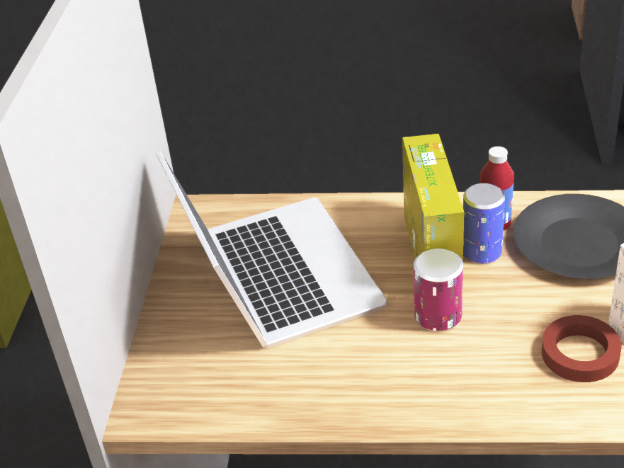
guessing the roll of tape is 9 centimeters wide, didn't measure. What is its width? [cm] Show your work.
Depth ≈ 147.8 cm
Opposite edges: (541, 344), (620, 353)
Span in pixels = √((620 - 541)² + (353 - 344)²) = 80 px
Focal length ≈ 1010 px
True span = depth × span in pixels / focal length = 147.8 × 80 / 1010 = 11.7 cm
